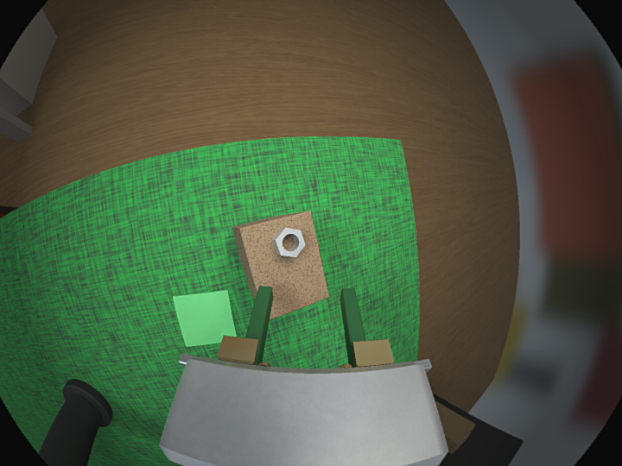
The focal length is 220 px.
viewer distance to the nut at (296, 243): 157 mm
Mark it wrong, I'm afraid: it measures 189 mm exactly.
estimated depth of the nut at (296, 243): 189 mm
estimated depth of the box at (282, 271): 192 mm
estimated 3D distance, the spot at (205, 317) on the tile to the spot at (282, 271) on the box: 164 mm
